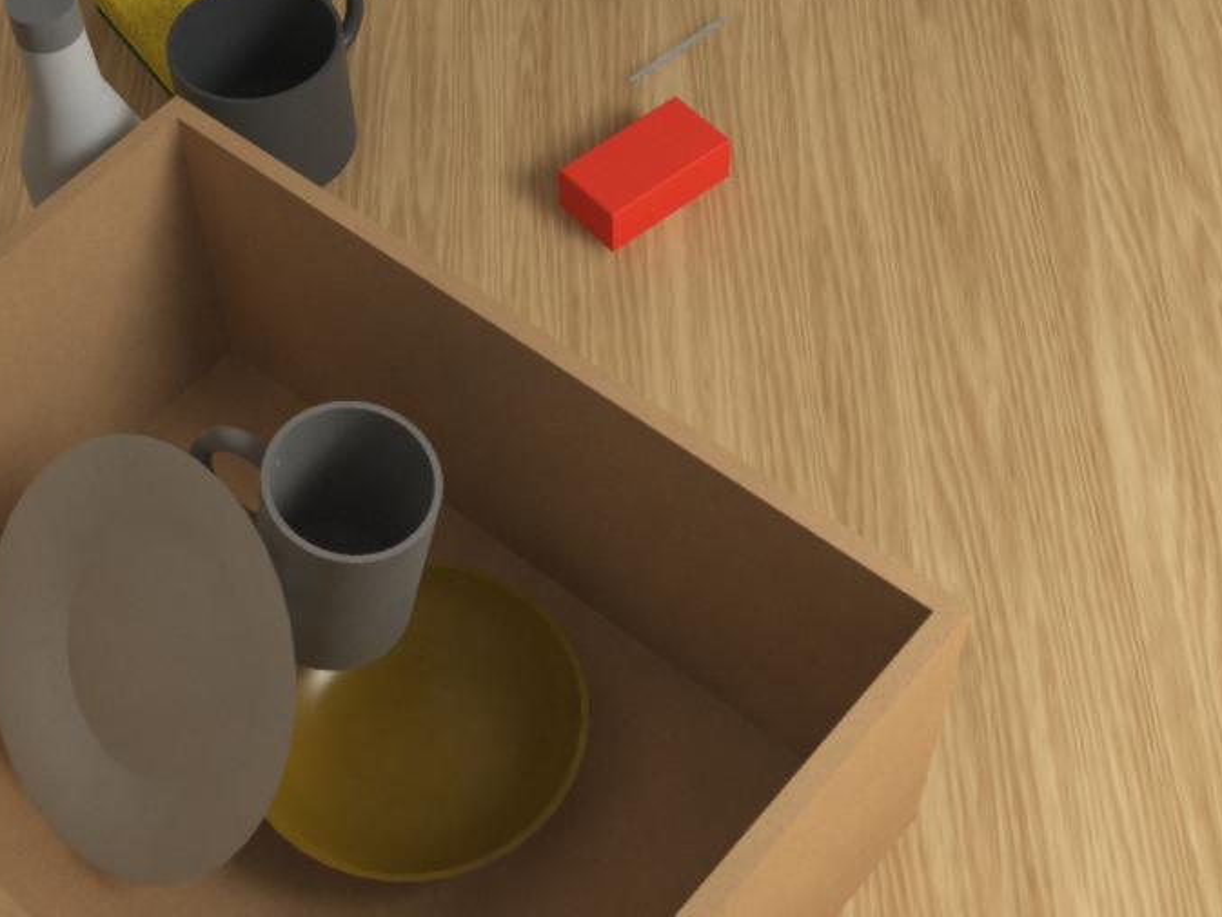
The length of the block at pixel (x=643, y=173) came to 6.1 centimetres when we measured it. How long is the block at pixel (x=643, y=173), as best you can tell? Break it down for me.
Real span = 6.1 cm (as stated)
So the length is 6.1 cm.
